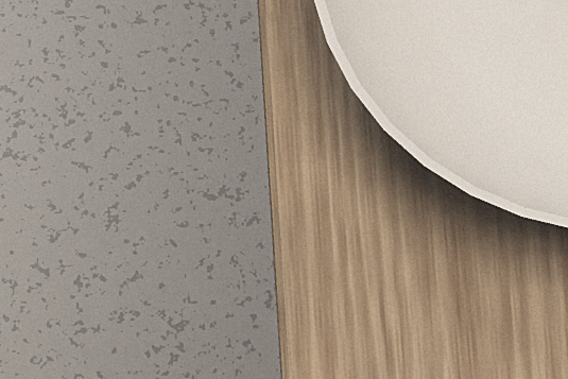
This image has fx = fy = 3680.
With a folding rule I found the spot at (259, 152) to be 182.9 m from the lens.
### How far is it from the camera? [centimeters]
That 182.9 m doesn't fit this picture. I'd estimate 182.9 centimetres.

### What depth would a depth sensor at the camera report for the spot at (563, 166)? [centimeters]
It's about 110.7 centimetres away.

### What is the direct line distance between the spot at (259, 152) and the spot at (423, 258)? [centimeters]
Looks like 72.4 centimetres.

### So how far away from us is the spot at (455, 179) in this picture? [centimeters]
About 107.4 centimetres.

